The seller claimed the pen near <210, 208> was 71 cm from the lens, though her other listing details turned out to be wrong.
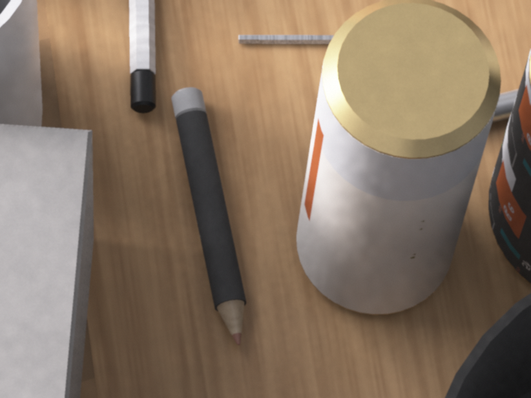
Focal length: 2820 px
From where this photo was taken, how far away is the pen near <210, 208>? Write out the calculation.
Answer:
True span: about 1.0 cm
Edges: (196, 219), (227, 213)
Apparent span = sqrt((227 - 196)^2 + (219 - 213)^2) = 32 px
Distance = focal length * true span / apparent span = 2820 * 1.0 / 32 = 88.1 cm
